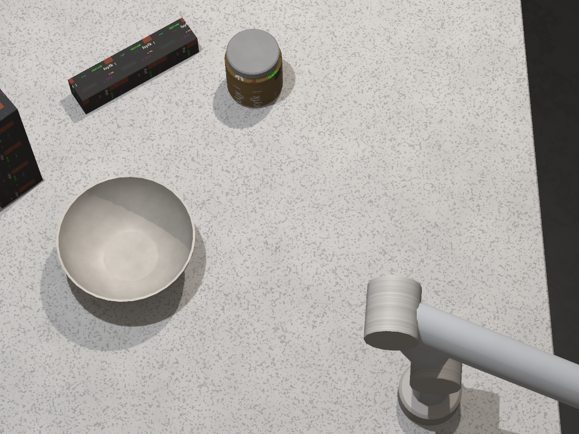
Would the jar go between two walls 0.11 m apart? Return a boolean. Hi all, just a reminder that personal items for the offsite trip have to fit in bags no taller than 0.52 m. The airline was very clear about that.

True

